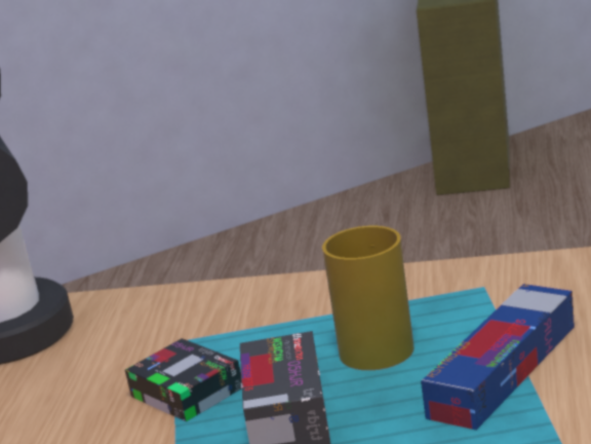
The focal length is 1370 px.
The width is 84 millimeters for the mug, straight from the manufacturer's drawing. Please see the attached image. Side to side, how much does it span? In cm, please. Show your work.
Real span = 8.4 cm (your figure)
So the width is 8.4 cm.
